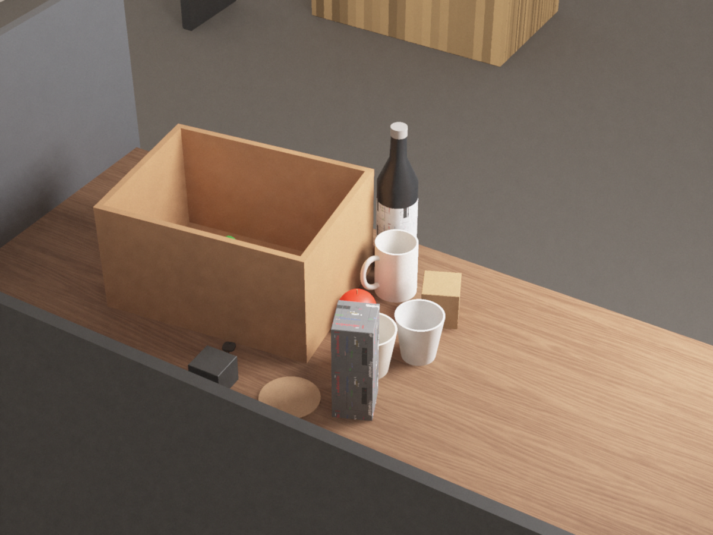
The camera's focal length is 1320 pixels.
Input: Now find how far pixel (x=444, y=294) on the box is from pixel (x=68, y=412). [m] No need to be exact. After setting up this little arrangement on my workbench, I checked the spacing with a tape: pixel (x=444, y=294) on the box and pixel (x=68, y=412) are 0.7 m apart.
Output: 0.7
